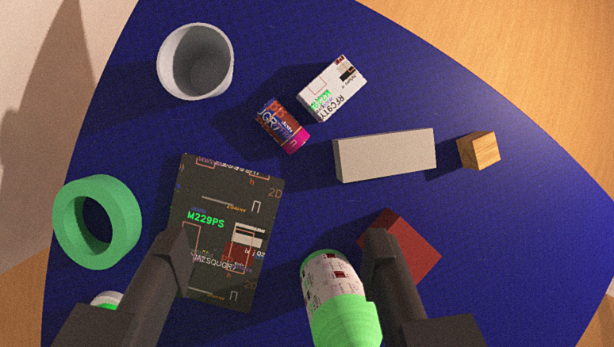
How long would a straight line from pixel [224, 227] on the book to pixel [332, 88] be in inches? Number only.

8.1

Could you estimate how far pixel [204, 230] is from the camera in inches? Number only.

14.6

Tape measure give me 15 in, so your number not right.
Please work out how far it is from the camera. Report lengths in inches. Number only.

15

